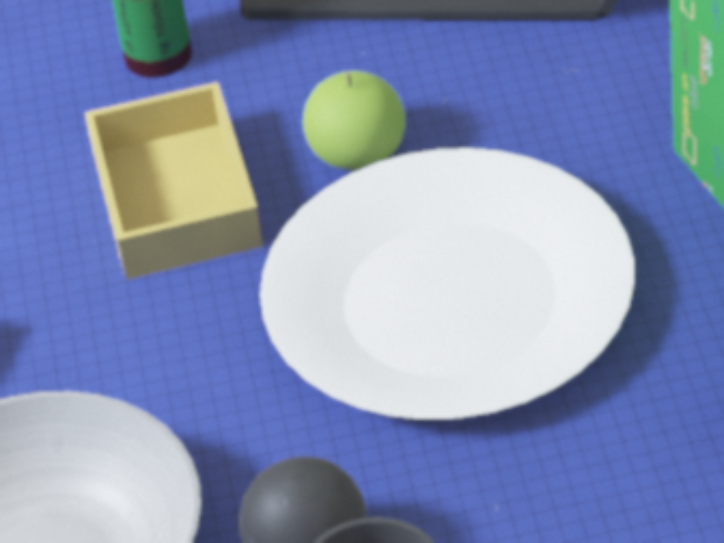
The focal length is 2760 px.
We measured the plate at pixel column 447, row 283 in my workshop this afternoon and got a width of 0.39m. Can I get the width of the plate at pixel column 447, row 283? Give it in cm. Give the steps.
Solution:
Actual size = 39.0 cm (given)
Answer: 39.0 cm
